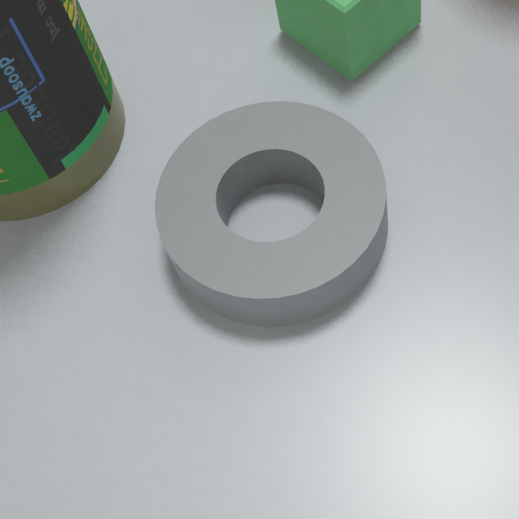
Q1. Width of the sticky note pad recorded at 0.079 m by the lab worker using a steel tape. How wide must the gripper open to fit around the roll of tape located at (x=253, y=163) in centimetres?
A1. 6.7 centimeters

